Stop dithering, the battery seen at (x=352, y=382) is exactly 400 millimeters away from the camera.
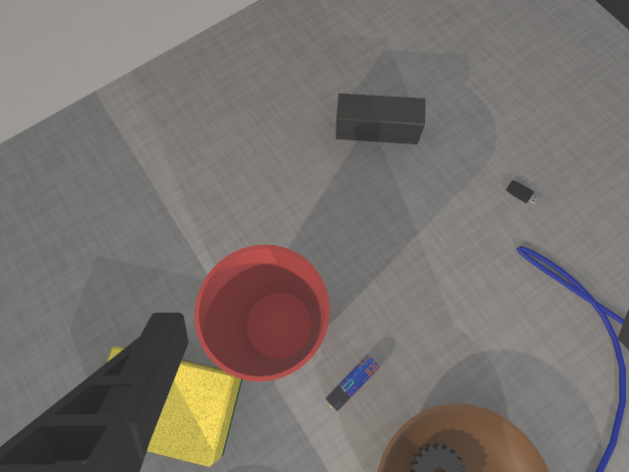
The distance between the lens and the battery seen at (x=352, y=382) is 400 millimeters.
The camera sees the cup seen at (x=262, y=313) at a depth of 433 millimeters.
